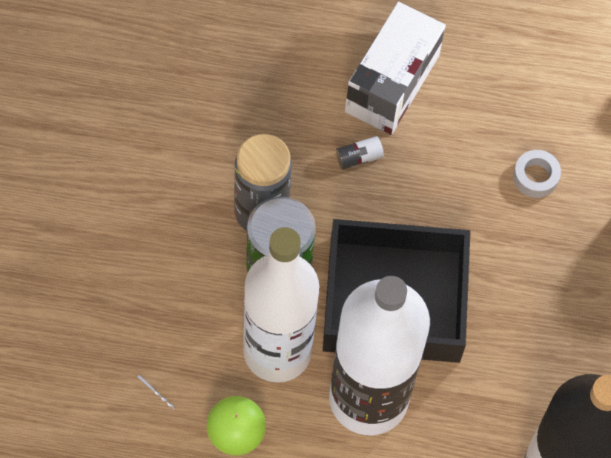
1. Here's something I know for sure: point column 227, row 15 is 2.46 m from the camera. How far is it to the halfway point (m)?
1.23 m
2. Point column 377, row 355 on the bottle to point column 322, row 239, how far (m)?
0.36 m
